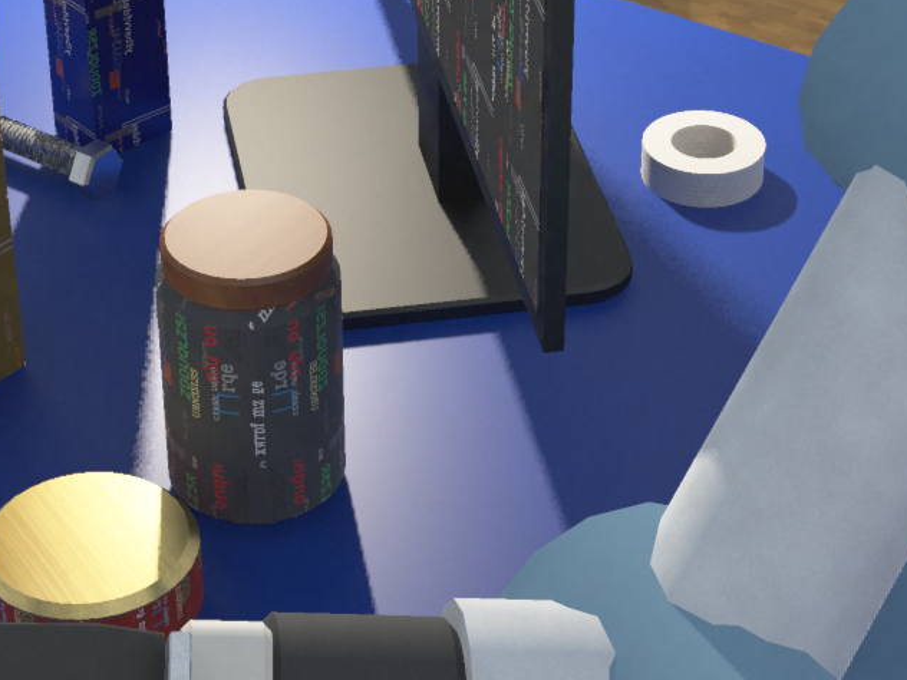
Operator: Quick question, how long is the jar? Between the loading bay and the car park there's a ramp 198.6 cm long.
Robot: 13.4 cm.
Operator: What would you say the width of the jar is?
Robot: 7.1 cm.
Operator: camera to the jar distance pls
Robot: 97.9 cm.
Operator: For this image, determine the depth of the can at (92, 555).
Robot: 96.1 cm.
